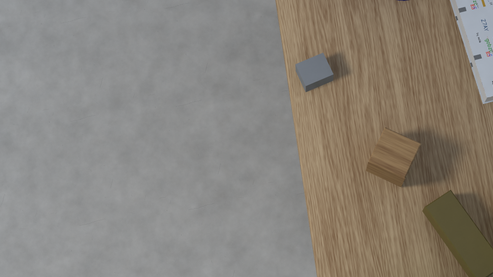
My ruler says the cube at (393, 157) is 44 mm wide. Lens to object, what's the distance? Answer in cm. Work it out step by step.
Actual size = 4.4 cm (from the question)
Edge pixels: (374, 148), (411, 165)
Size in pixels = √((411 - 374)² + (165 - 148)²) = 41 px
Focal length ≈ 950 px
Distance from the camera = focal length · actual size / size in pixels = 950 · 4.4 / 41 = 102.0 cm
